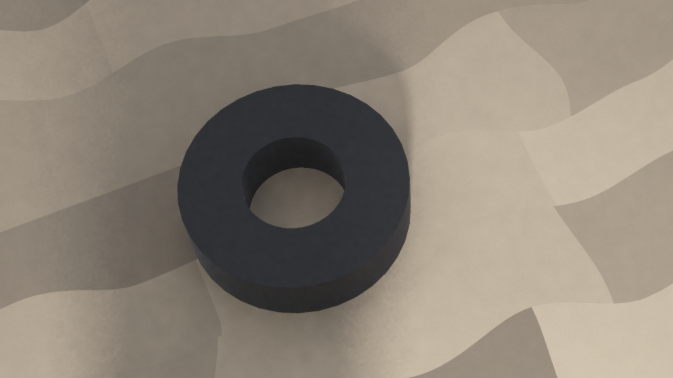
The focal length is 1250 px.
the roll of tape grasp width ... 7.1 centimeters
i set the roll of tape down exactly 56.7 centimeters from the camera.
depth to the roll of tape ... 56.7 centimeters
